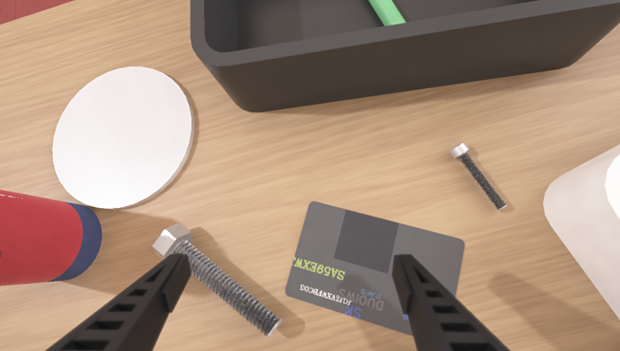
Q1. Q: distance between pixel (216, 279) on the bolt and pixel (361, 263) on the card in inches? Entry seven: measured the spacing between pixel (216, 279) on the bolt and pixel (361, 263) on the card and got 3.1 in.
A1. 3.1 in

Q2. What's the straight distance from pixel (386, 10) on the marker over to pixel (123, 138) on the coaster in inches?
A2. approximately 7.3 in

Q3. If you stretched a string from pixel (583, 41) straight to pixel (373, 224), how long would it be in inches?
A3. approximately 5.5 in

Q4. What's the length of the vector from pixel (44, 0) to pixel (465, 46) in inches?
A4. approximately 73.4 in

